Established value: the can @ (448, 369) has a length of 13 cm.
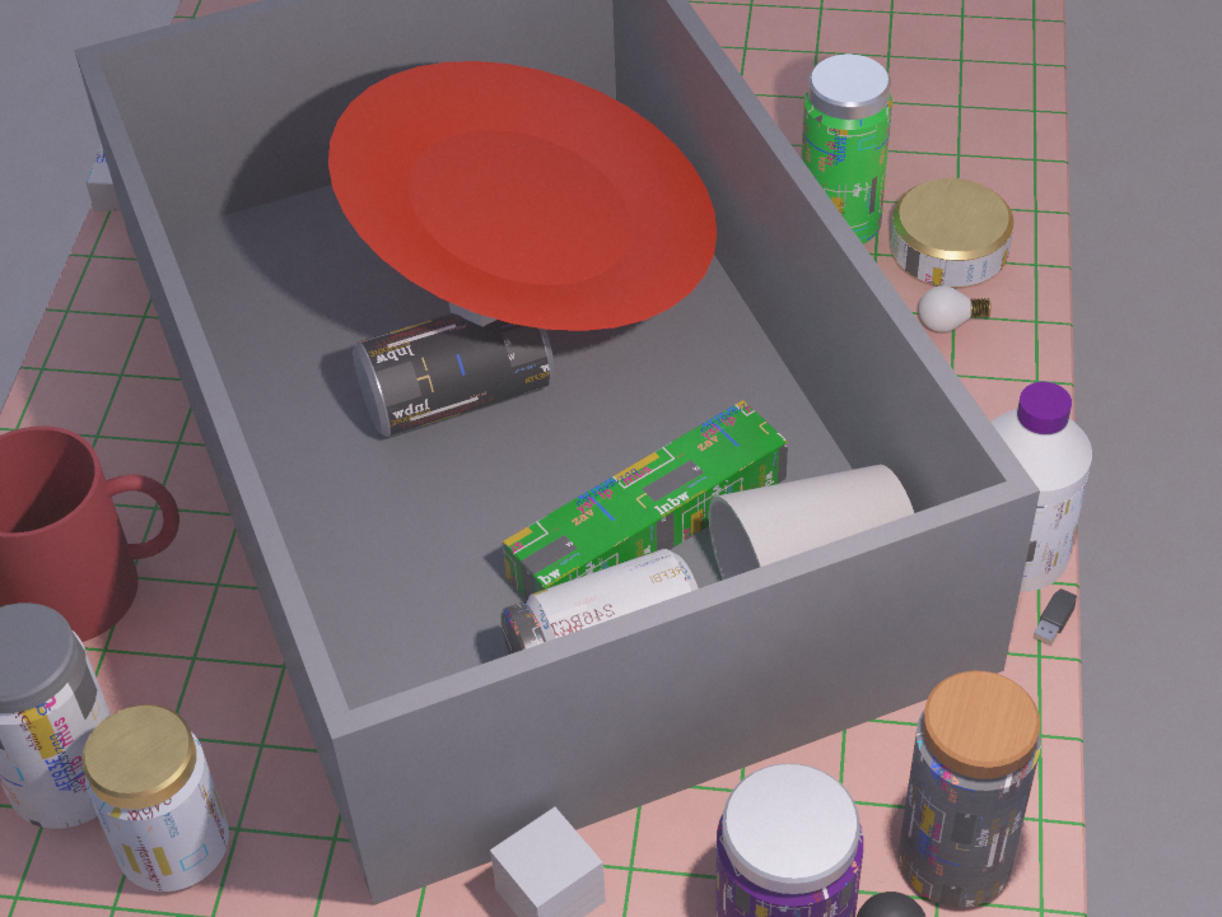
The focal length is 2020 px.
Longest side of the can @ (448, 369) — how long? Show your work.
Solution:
Real size = 13.0 cm (given)
There's nothing to calculate: the length is 13.0 cm.
